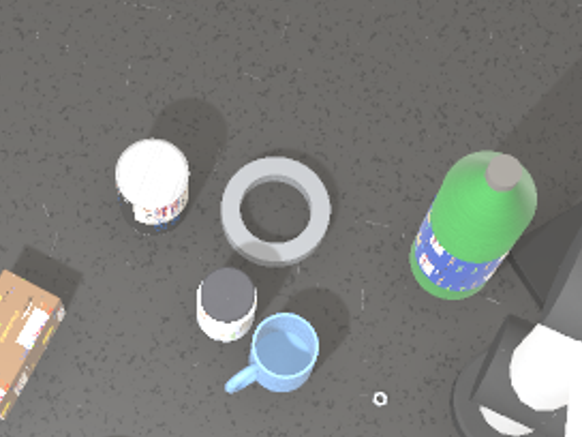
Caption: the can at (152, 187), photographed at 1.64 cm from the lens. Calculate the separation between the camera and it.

That 1.64 cm doesn't fit this picture. I'd estimate 1.64 meters.

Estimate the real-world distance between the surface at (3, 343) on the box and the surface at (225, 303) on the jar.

0.23 meters

